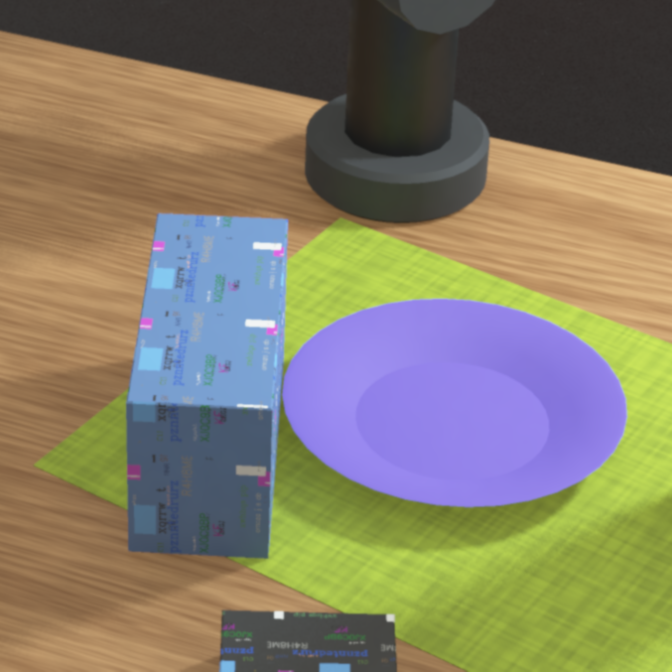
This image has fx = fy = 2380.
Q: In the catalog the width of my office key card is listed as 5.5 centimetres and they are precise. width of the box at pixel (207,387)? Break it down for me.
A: Distance from the camera ~ 115.2 cm
Edges: (130, 381), (280, 389)
Apparent span = sqrt((280 - 130)**2 + (389 - 381)**2) = 150 px
Real span = distance from the camera * apparent span / focal length = 115.2 * 150 / 2380 = 7.3 cm
